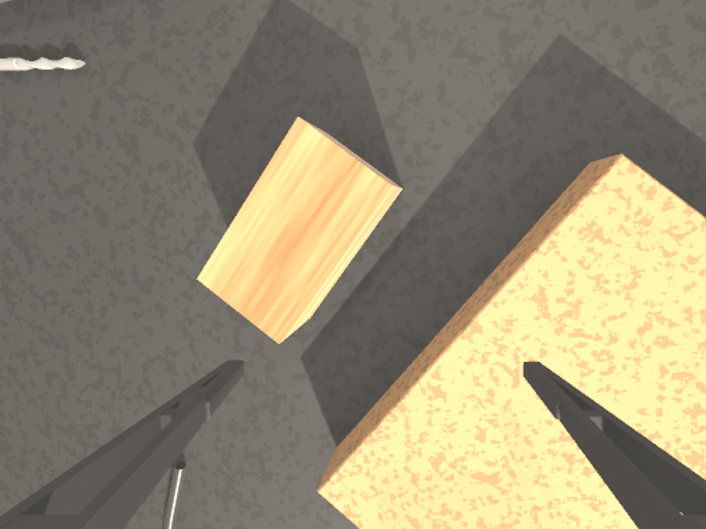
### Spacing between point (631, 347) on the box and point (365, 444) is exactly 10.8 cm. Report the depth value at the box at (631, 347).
11.7 cm

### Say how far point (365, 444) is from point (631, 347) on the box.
10.8 cm

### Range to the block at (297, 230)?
13.7 cm

